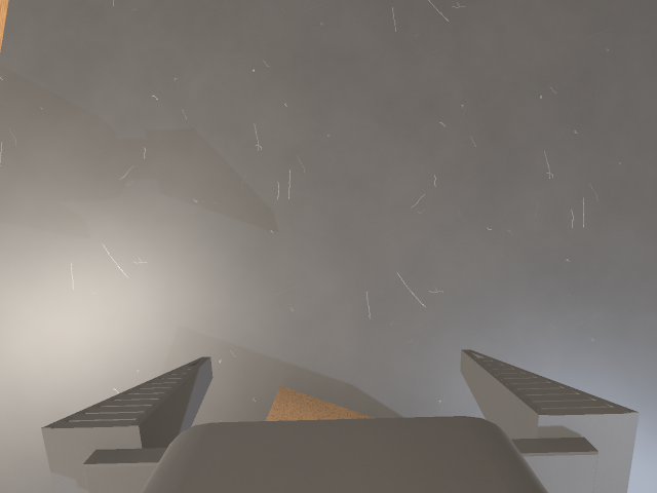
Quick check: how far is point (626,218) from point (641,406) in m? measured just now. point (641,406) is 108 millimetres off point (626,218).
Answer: 0.108 m.
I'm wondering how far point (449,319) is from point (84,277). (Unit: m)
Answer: Approximately 0.215 m.
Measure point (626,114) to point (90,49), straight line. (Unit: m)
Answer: Approximately 0.327 m.
